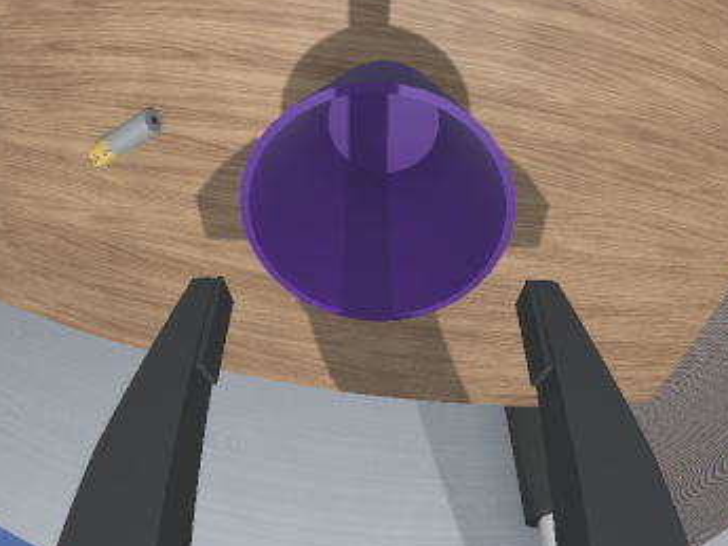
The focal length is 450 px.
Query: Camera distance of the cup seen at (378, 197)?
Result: around 21.2cm
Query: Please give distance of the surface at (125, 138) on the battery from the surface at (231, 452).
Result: around 49.2cm
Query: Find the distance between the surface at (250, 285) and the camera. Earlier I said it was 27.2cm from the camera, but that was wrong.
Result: around 28.7cm
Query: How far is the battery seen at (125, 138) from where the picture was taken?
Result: around 21.1cm
